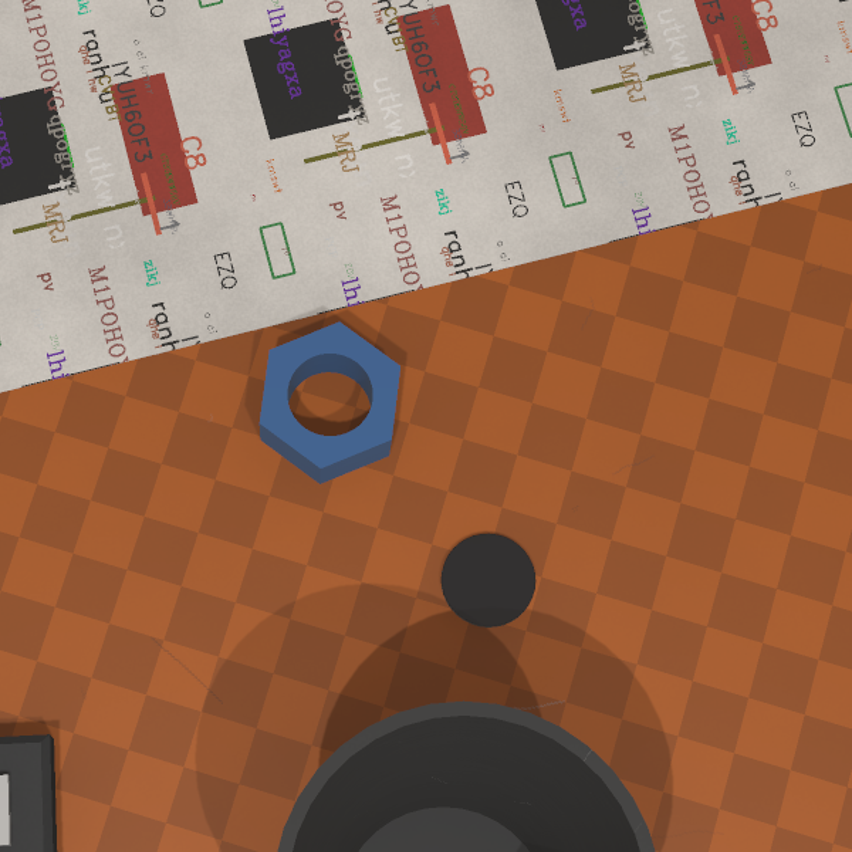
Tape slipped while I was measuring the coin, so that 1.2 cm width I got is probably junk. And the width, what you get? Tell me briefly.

About 2.2 cm across.

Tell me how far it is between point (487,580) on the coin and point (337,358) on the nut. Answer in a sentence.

My estimate is 6.5 cm.

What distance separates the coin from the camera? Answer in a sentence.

The depth is 58.2 cm.

